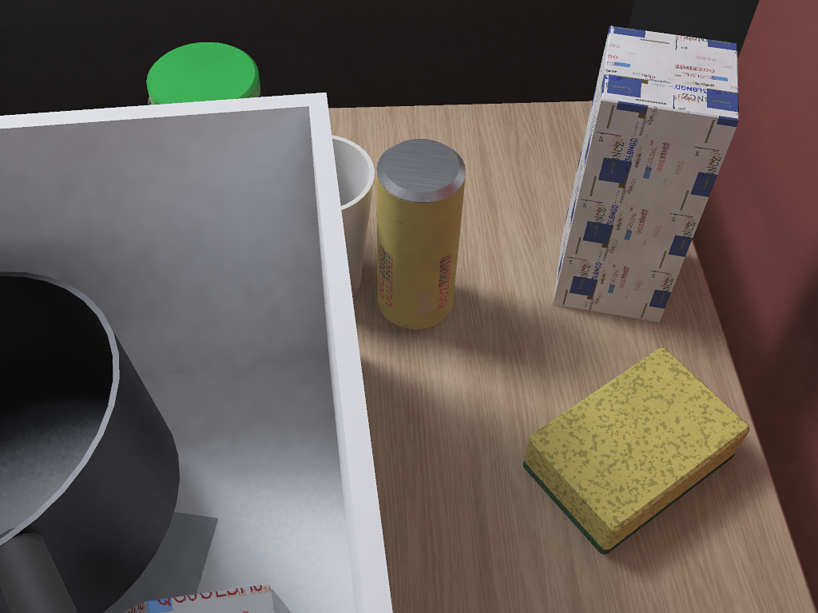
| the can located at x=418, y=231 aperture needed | 0.051m |
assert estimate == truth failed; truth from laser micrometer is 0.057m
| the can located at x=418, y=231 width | 0.057m |
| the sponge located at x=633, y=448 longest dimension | 0.133m |
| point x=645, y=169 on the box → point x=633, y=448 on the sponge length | 0.183m |
